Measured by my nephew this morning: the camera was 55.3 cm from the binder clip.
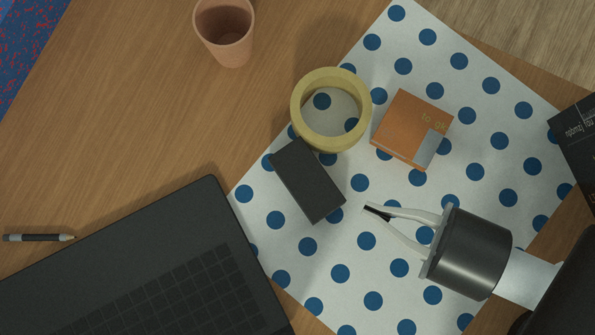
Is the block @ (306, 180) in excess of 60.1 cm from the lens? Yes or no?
yes
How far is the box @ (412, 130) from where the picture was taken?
76.6 cm
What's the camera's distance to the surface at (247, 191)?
78 cm
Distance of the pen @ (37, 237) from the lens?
76.3 cm
